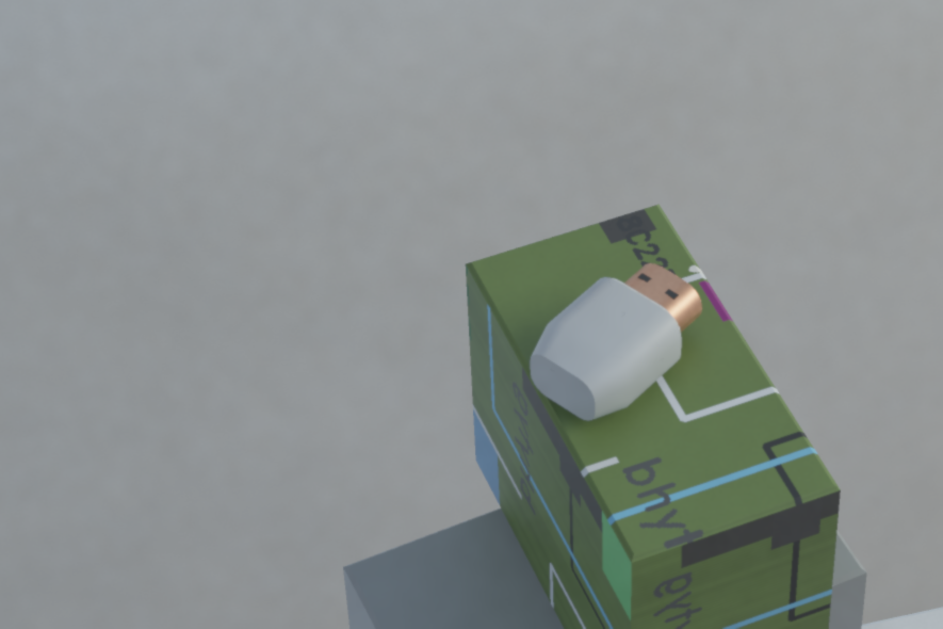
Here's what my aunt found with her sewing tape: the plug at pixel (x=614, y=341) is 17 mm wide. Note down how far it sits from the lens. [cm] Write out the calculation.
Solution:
Real span = 1.7 cm (given)
Edges: (578, 297), (654, 381)
Span in the image = √((654 − 578)² + (381 − 297)²) = 113 px
Focal length ≈ 2860 px
Distance from the camera = focal length × real span ÷ span in the image = 2860 × 1.7 ÷ 113 = 43.0 cm
